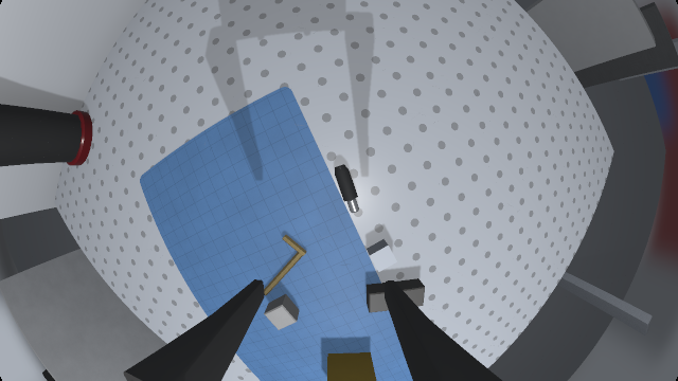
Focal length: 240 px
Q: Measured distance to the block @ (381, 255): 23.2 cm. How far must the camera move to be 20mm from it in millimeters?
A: 212mm
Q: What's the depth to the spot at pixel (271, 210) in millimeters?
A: 245mm
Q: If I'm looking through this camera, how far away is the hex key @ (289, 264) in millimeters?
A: 245mm
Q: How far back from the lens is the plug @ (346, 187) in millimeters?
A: 231mm
